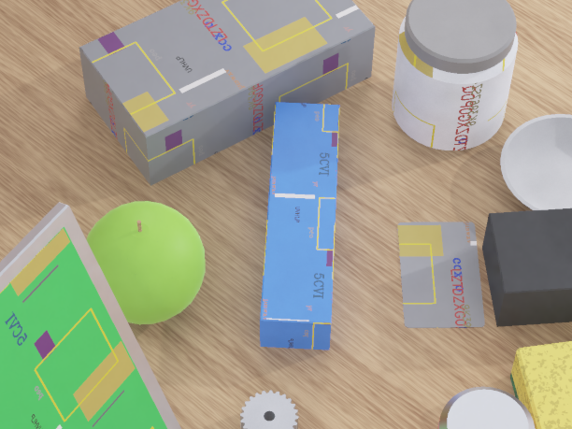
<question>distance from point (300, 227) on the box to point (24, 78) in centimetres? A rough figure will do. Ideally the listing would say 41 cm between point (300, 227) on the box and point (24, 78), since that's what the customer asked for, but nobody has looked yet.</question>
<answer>26</answer>
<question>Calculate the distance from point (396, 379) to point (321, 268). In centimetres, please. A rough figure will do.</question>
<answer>9</answer>
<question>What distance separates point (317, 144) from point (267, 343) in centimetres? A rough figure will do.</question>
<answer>15</answer>
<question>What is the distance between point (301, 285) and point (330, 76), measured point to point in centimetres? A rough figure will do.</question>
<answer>19</answer>
